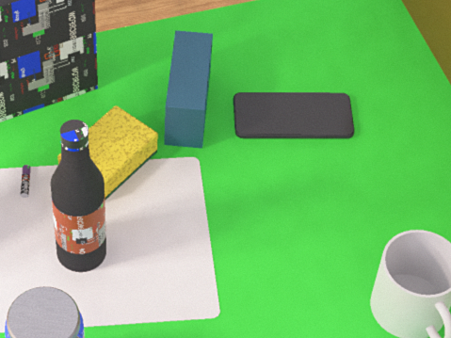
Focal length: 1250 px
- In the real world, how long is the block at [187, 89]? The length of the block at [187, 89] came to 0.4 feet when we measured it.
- 0.4 feet
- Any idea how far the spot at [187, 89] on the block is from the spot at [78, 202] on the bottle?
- 0.7 feet
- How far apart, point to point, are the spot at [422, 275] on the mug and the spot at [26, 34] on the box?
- 1.5 feet
